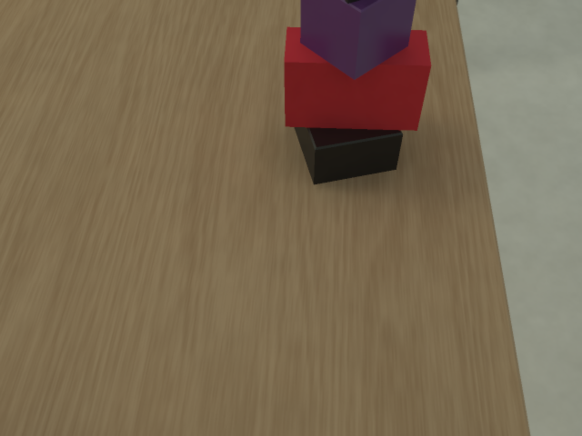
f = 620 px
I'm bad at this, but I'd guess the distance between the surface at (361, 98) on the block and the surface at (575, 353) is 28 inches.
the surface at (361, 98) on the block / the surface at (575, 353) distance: 38 inches
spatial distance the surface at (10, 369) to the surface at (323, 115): 9 inches
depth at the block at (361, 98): 14 inches
